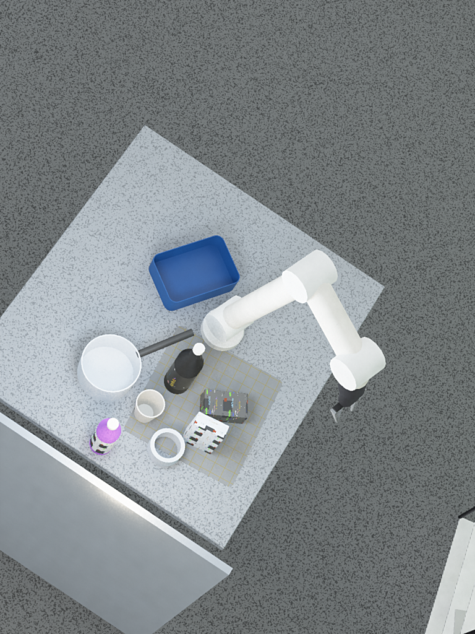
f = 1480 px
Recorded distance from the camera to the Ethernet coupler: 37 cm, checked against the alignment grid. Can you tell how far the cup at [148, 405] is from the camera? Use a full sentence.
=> Seen from the camera, the cup at [148, 405] lies at a depth of 423 cm.
